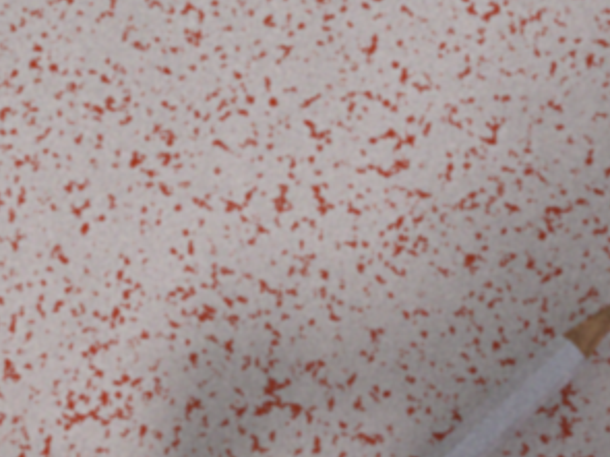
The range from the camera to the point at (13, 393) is 17 cm.
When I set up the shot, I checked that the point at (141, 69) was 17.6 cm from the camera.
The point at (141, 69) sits 17.6 cm from the camera.
